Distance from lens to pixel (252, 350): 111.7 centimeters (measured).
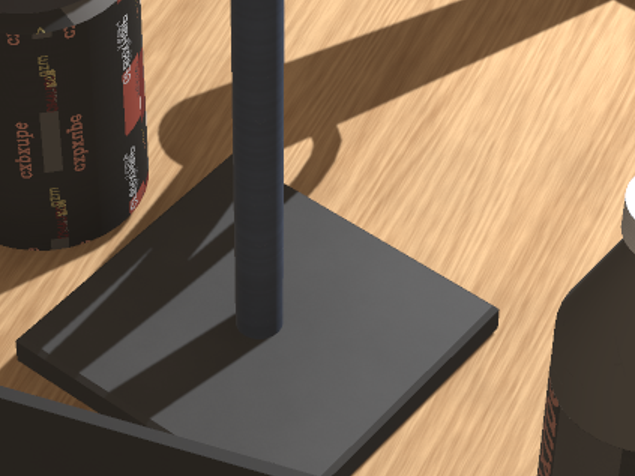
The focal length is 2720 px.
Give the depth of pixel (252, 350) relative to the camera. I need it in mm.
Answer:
1117 mm
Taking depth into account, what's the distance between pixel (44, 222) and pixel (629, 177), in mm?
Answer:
261 mm
